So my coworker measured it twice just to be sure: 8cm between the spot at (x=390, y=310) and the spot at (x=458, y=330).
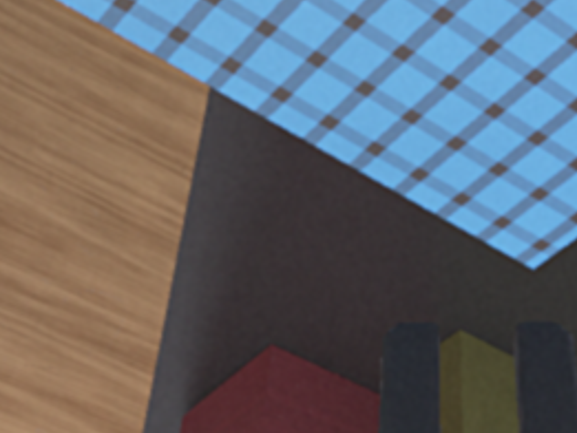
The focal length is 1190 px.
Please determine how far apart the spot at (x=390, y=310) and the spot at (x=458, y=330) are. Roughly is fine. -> 8cm
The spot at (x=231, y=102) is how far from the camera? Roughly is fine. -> 105cm
